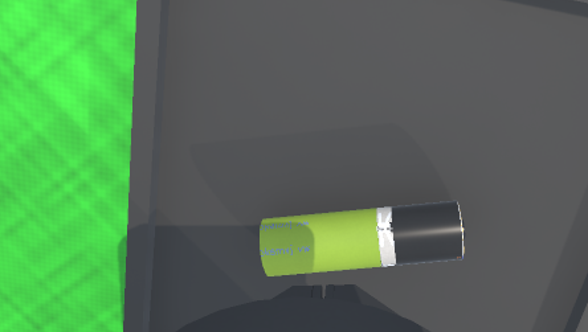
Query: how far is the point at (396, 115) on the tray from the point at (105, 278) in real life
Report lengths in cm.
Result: 13.4 centimeters
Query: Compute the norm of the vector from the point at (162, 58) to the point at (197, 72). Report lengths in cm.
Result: 1.2 centimeters
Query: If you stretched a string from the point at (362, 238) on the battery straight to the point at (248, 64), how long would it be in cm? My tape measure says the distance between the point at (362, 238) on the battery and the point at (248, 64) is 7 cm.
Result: 7 centimeters
